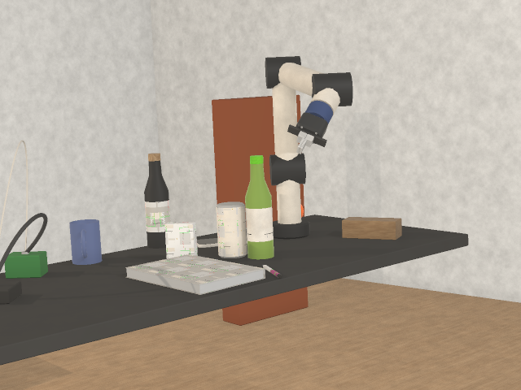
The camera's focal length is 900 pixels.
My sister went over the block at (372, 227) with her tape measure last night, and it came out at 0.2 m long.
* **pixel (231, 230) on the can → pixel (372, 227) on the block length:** 0.52 m.
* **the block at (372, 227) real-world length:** 0.2 m.
